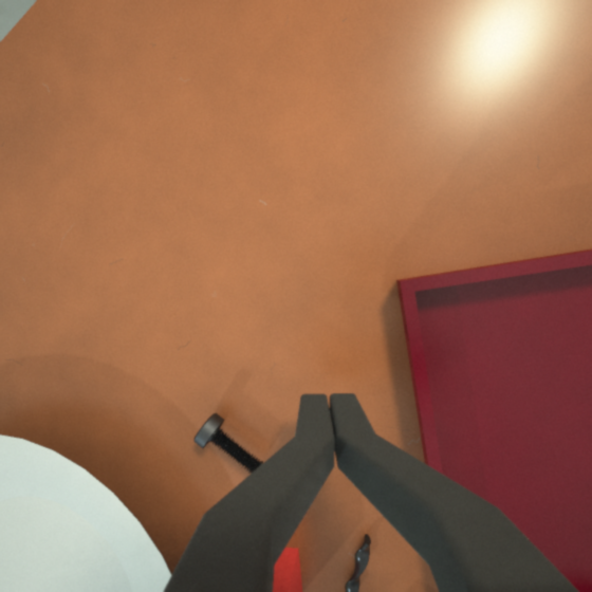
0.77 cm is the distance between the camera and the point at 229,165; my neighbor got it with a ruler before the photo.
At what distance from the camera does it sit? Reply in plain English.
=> That 0.77 cm doesn't fit this picture. I'd estimate 15.3 cm.
